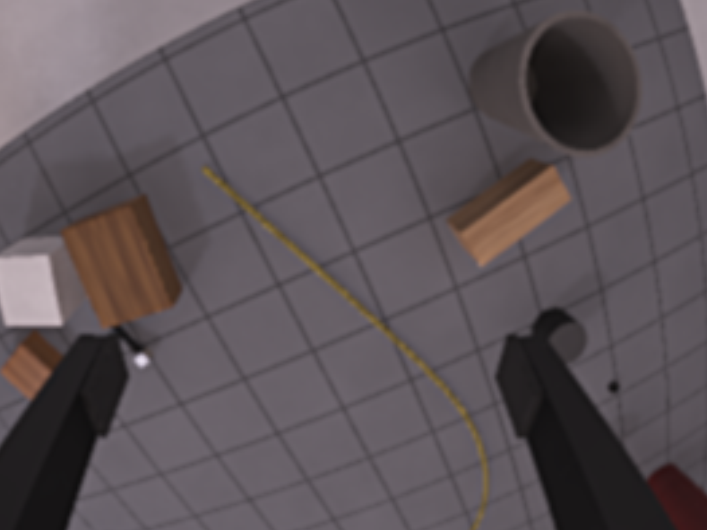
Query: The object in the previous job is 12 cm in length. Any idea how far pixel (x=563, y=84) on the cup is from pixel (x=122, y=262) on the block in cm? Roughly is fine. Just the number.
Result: 28
